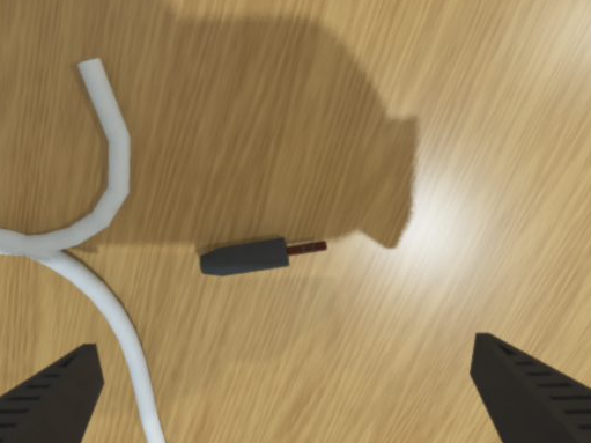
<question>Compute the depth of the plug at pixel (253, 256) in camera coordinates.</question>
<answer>148 millimeters</answer>
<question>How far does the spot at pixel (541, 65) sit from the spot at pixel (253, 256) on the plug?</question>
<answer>109 millimeters</answer>
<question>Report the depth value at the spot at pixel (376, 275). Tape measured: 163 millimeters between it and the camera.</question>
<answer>163 millimeters</answer>
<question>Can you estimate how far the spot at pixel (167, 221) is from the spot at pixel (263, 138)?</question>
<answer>46 millimeters</answer>
